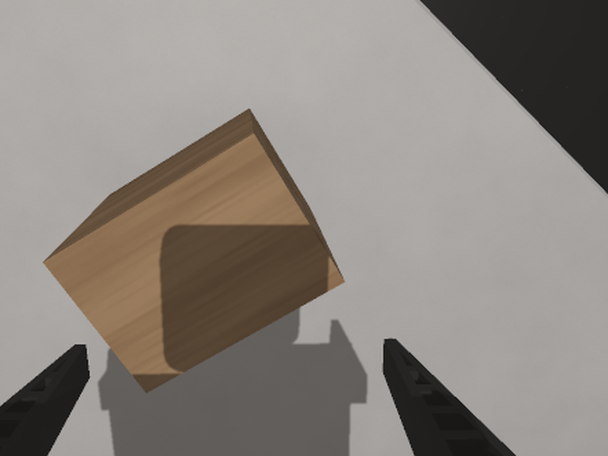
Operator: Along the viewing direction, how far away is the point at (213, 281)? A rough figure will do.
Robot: 14cm
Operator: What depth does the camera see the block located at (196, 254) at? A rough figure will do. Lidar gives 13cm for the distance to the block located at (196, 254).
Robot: 13cm
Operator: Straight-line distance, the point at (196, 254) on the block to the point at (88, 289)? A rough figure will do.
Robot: 3cm
